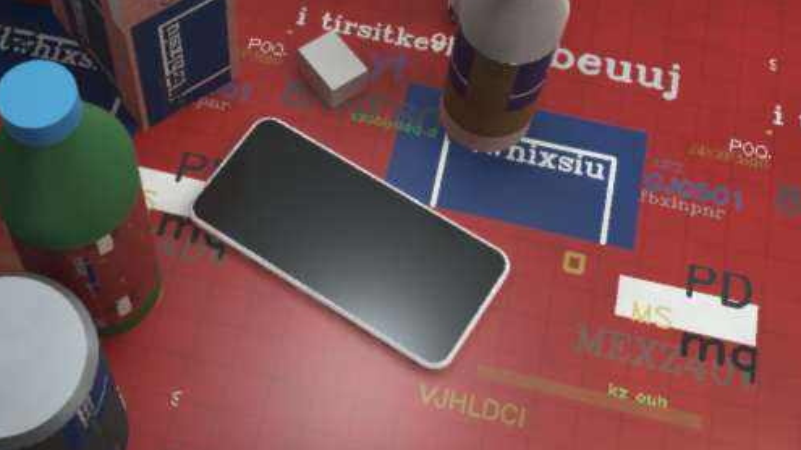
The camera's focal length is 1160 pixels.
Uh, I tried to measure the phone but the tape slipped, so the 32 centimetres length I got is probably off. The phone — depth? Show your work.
Actual span ≈ 15.4 cm
Opposite edges: (224, 160), (477, 320)
Apparent span = sqrt((477 - 224)^2 + (320 - 160)^2) = 299 px
Distance = focal length * actual span / apparent span = 1160 * 15.4 / 299 = 59.7 cm
